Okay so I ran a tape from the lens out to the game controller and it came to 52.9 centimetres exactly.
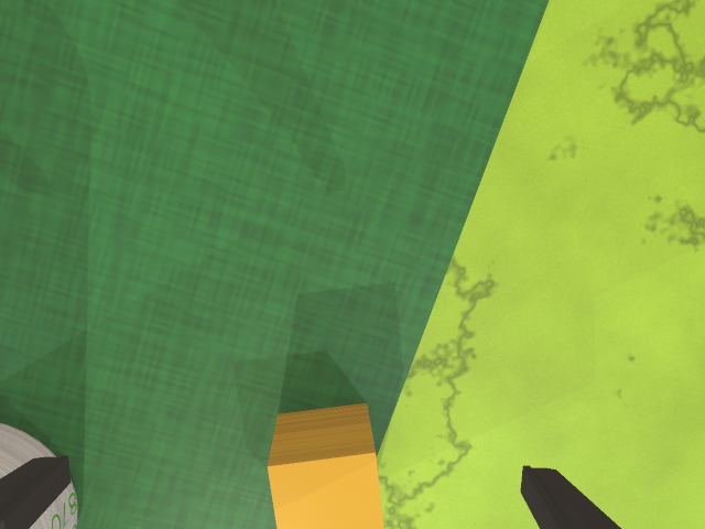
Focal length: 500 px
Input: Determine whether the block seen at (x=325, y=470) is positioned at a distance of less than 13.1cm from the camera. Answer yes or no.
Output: no
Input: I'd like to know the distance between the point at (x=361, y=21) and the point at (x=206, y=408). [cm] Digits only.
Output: 15.6
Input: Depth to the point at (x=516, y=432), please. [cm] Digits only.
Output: 20.7
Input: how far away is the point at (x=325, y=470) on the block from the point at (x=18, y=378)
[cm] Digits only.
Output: 12.4
